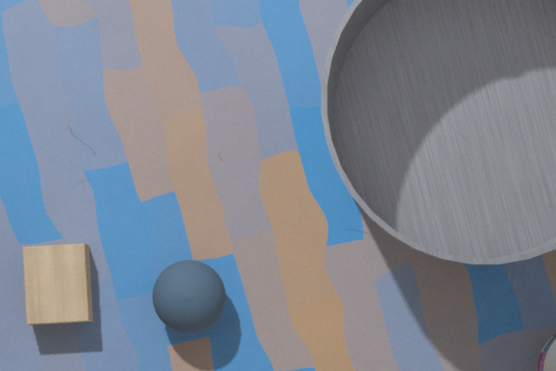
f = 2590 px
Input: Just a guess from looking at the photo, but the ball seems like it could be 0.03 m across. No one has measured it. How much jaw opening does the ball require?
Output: about 0.04 m
